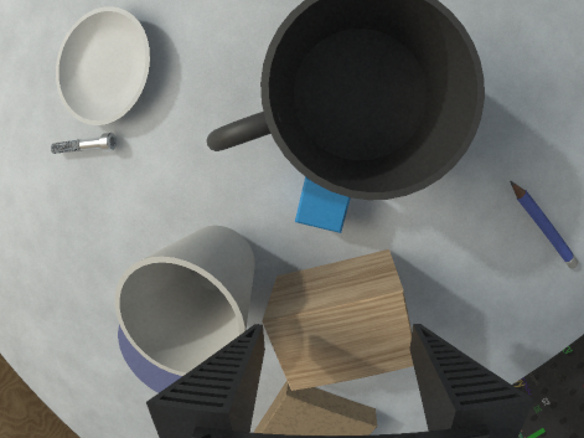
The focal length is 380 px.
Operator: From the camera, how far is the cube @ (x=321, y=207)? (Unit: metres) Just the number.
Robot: 0.206
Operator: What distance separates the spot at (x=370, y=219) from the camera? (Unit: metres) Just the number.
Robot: 0.232
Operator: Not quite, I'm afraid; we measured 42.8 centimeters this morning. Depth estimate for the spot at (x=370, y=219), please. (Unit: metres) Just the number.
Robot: 0.428
